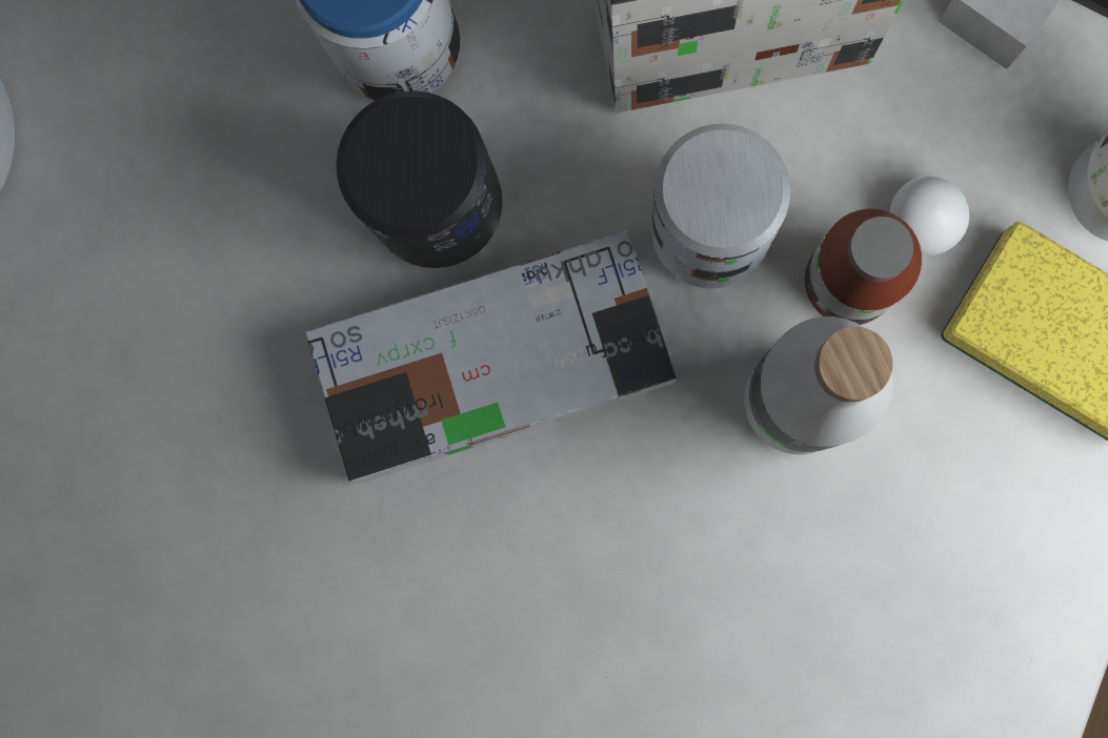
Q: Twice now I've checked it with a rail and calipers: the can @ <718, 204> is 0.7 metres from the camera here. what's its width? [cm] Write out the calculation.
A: Depth = 70.0 cm, as given
Opposite edges: (655, 175), (776, 235)
Size in pixels = √((776 − 655)² + (235 − 175)²) = 135 px
Focal length ≈ 1640 px
Real size = depth × size in pixels ÷ focal length = 70.0 × 135 ÷ 1640 = 5.8 cm
